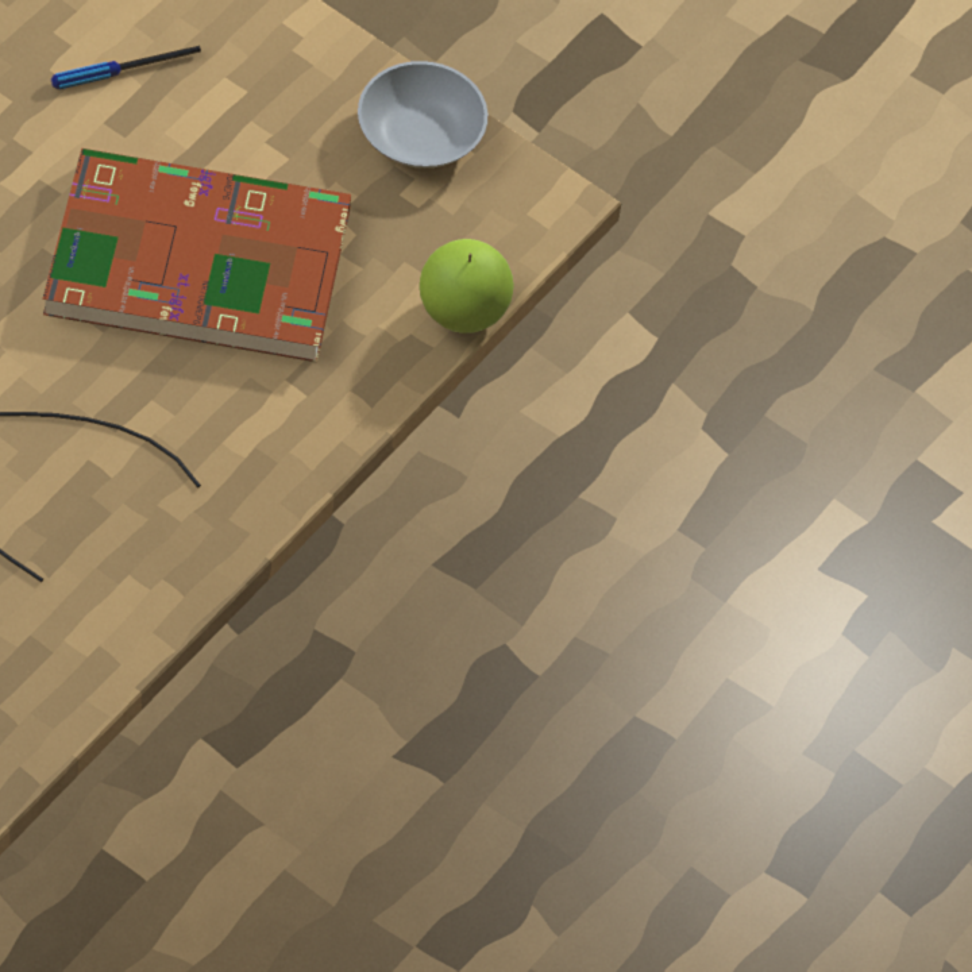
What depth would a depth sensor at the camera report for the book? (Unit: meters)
3.63 metres

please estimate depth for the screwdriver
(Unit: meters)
3.74 metres

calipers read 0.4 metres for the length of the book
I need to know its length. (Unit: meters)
0.4 metres

